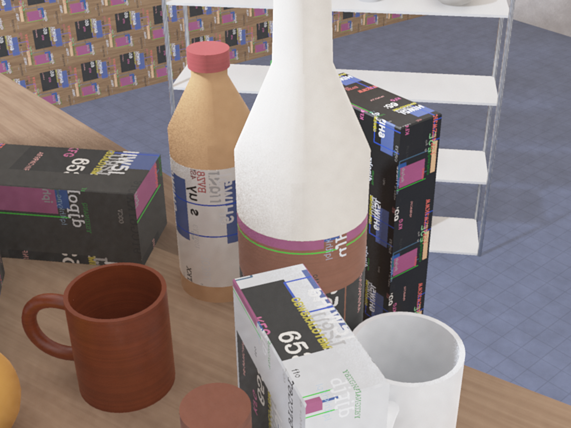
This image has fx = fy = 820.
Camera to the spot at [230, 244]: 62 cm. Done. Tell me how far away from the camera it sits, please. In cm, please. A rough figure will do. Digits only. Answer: 62
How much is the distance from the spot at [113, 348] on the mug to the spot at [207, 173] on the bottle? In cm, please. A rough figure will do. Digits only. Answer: 14
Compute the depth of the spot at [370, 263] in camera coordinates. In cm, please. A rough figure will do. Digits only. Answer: 54
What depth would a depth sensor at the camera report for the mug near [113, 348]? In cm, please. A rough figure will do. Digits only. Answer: 51
